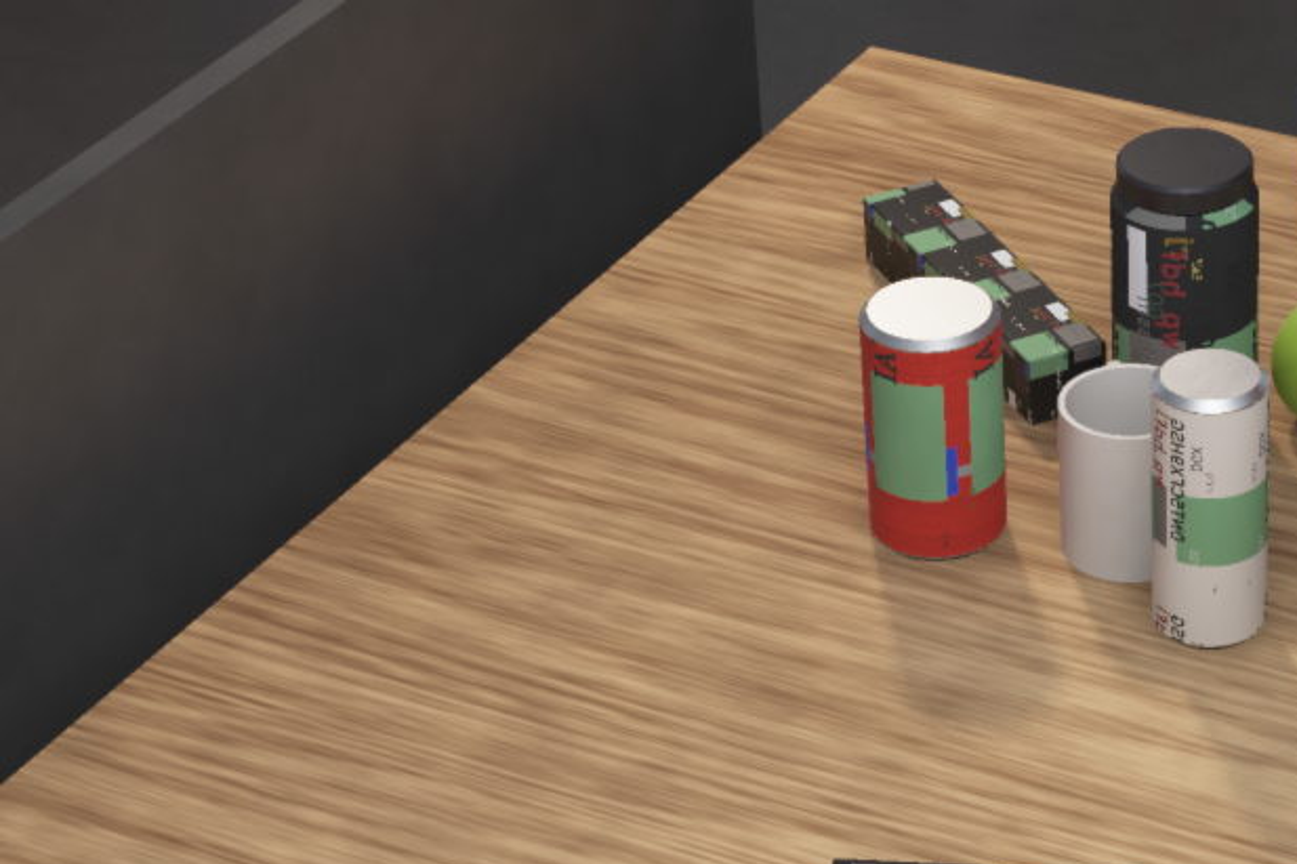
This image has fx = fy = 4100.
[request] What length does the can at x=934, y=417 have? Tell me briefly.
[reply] 0.13m or so.
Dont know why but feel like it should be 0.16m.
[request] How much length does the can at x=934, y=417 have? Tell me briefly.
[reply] 0.13m end to end.
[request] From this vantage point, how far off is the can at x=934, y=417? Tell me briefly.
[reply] It's about 1.9m away.
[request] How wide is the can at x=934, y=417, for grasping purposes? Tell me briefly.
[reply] Close to 0.06m.
